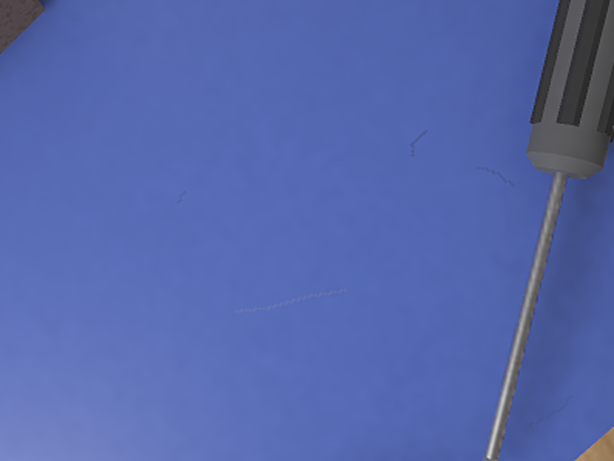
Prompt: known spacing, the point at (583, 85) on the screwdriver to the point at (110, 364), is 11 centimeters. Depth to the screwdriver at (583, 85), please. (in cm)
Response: 11.8

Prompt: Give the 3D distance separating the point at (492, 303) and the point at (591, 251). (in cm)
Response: 2.3

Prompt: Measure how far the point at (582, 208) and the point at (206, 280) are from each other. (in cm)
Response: 8

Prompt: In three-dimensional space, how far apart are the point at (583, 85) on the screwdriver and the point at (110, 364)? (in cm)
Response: 11

